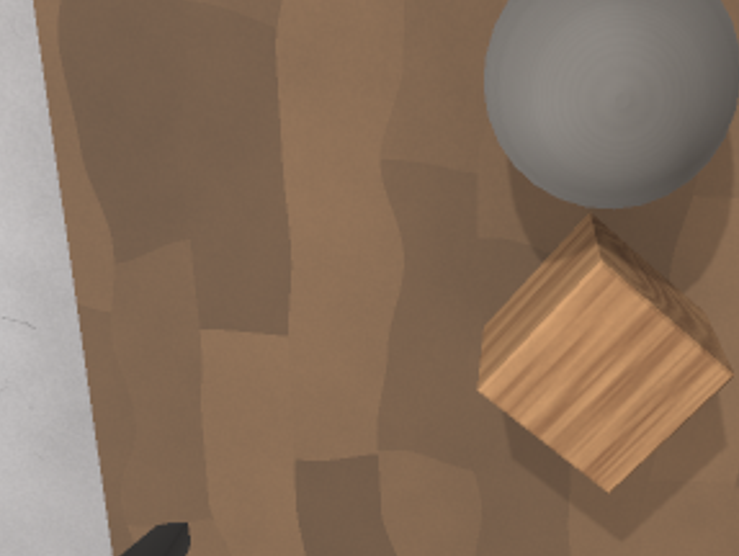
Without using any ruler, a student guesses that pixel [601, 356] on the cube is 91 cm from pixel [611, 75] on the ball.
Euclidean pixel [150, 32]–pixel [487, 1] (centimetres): 6
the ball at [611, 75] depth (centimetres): 14
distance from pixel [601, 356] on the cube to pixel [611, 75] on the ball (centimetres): 5
